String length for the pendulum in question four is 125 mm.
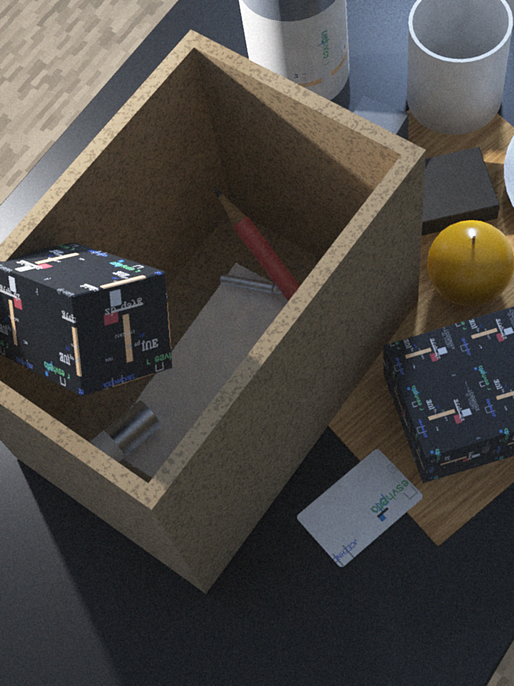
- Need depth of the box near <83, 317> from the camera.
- 673 mm.
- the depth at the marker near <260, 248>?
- 880 mm.
